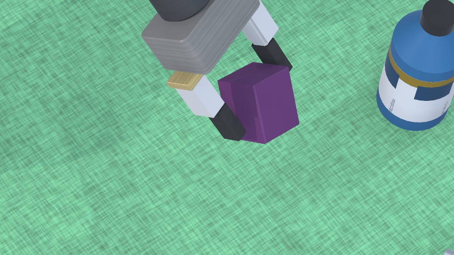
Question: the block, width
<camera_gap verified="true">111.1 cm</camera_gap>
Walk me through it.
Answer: Distance from the camera ≈ 111.1 cm (from the question)
Endpoints: (234, 114), (292, 87)
Size in the image = sqrt((292 - 234)^2 + (114 - 87)^2) = 64 px
Focal length ≈ 1510 px
True size = distance from the camera * size in the image / focal length = 111.1 * 64 / 1510 = 4.7 cm
